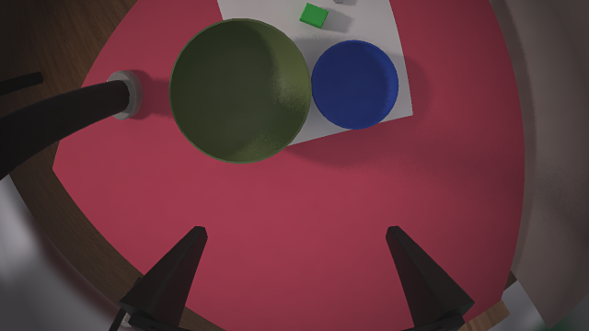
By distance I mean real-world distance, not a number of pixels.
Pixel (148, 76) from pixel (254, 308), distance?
Close to 25.7 inches.
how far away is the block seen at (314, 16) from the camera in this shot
I'd estimate 9.7 inches.
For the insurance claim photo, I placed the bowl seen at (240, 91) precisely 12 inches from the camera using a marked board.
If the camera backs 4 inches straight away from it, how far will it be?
That would be 16 inches.
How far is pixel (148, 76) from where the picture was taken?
The depth is 11.6 inches.
